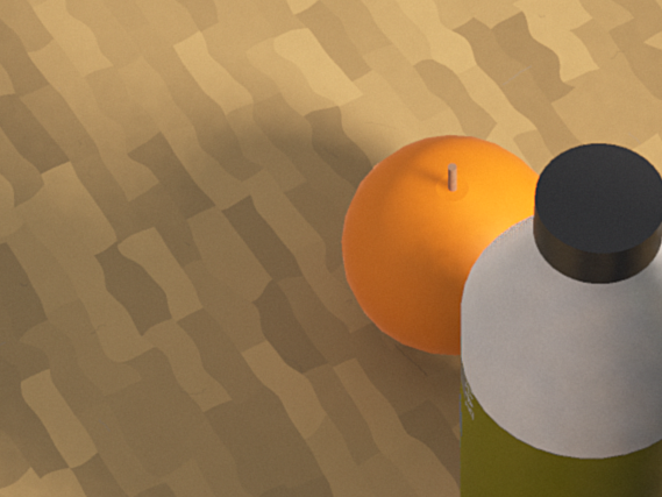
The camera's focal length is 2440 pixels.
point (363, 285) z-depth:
68.7 cm.
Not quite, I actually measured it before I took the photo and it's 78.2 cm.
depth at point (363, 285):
78.2 cm.
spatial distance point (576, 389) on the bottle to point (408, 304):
13.3 cm.
